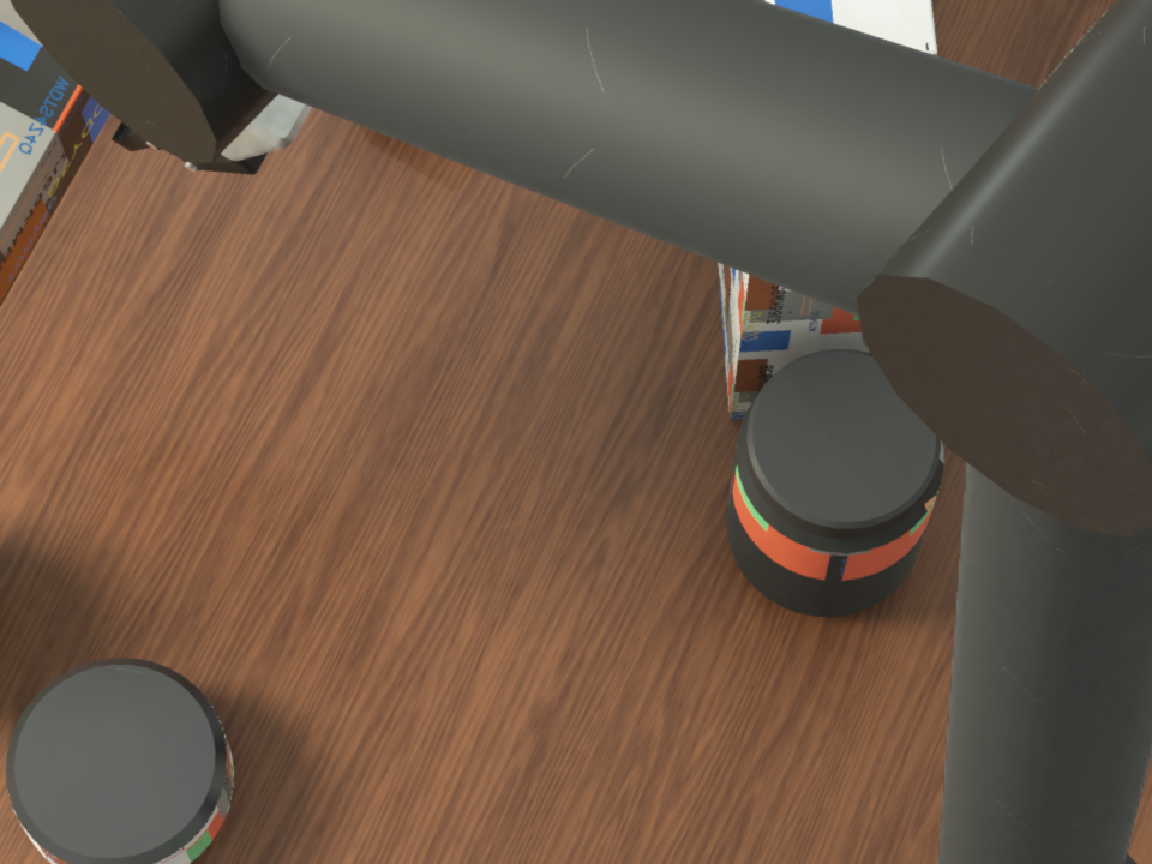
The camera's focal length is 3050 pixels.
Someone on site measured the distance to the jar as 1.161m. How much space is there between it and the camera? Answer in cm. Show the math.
Distance from the camera = 116.1 cm, as given
So the depth is 116.1 cm.
